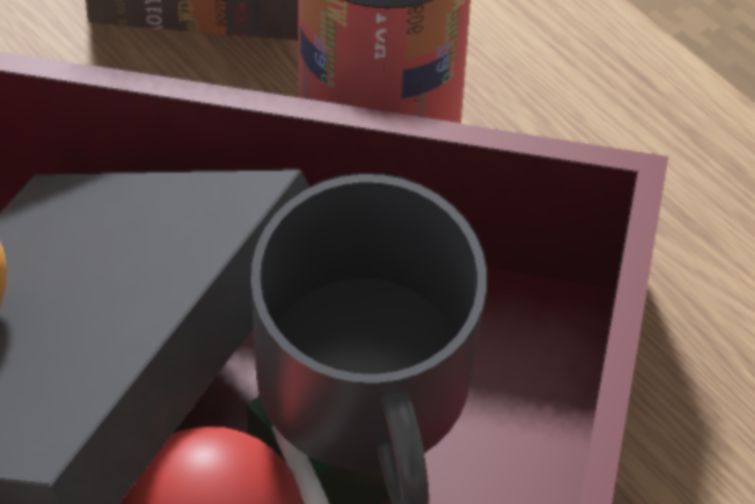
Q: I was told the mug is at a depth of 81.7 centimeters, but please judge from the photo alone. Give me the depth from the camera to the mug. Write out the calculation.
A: Actual span ≈ 8.0 cm
Opposite edges: (254, 324), (474, 361)
Span in the image = sqrt((474 - 254)^2 + (361 - 324)^2) = 223 px
Focal length ≈ 2100 px
Distance = focal length * actual span / span in the image = 2100 * 8.0 / 223 = 75.3 cm
